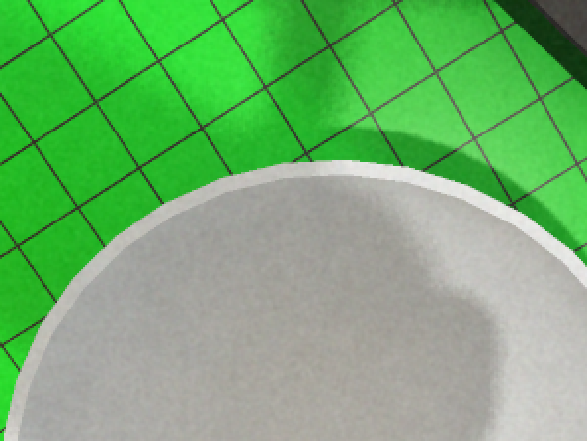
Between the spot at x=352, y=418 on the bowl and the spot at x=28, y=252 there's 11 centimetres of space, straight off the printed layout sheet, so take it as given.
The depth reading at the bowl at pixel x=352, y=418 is 27 centimetres.
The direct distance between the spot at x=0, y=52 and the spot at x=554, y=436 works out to 20 centimetres.
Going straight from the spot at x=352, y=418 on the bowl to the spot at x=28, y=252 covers 11 centimetres.
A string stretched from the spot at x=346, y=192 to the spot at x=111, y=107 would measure 8 centimetres.
